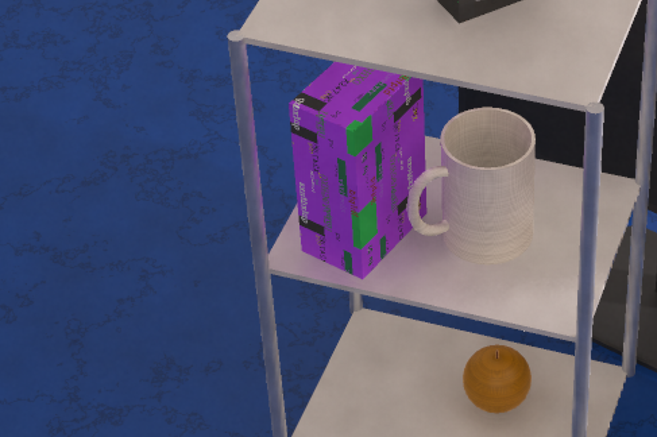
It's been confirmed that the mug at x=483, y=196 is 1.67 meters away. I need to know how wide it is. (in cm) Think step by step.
Distance ≈ 167.0 cm (from the question)
Opposite edges: (413, 184), (533, 187)
Size in pixels = √((533 − 413)² + (187 − 184)²) = 120 px
Focal length ≈ 1950 px
Actual size = distance × size in pixels / focal length = 167.0 × 120 / 1950 = 10.3 cm
